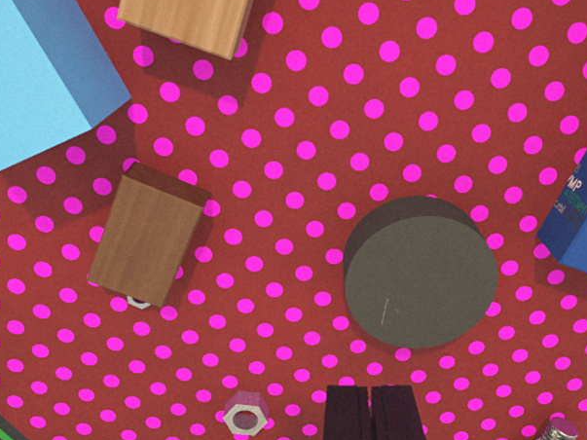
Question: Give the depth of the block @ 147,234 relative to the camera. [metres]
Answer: 0.197

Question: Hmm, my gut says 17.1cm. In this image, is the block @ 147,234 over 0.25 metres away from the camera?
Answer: no

